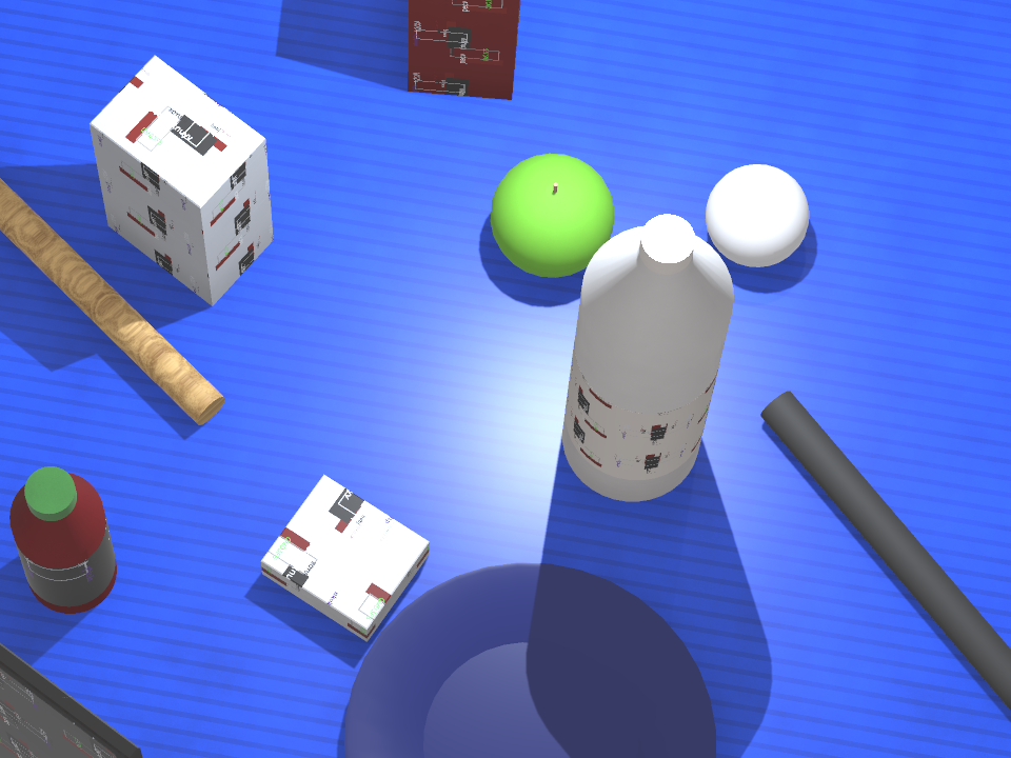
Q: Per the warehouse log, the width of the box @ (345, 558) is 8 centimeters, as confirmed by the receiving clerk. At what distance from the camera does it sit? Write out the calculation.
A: Physical size = 8.0 cm (given)
Opposite edges: (290, 521), (400, 593)
Apparent size = sqrt((400 - 290)^2 + (593 - 521)^2) = 131 px
Focal length ≈ 3370 px
Depth = focal length * physical size / apparent size = 3370 * 8.0 / 131 = 205.8 cm
